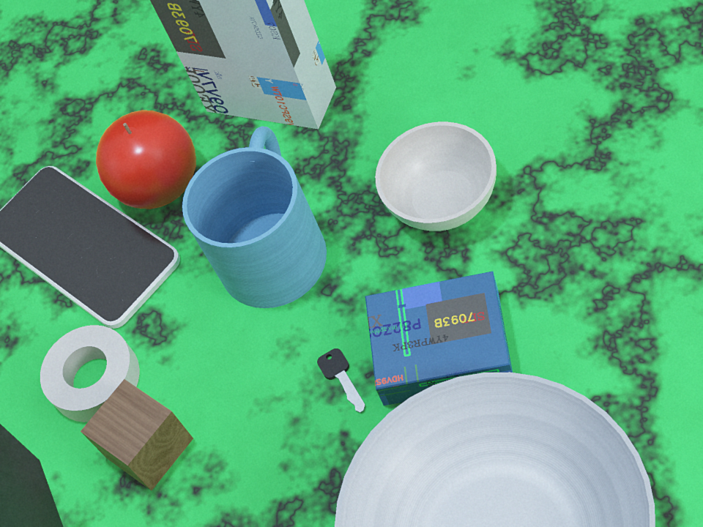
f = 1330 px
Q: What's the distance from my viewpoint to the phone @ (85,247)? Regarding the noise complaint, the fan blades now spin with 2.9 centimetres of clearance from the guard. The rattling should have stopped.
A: The depth is 96.8 centimetres.
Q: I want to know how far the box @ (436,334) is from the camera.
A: I'd say 84.7 centimetres.
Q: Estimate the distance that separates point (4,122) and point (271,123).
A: I get 22.5 centimetres.
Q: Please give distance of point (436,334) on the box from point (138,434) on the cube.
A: Looks like 19.9 centimetres.
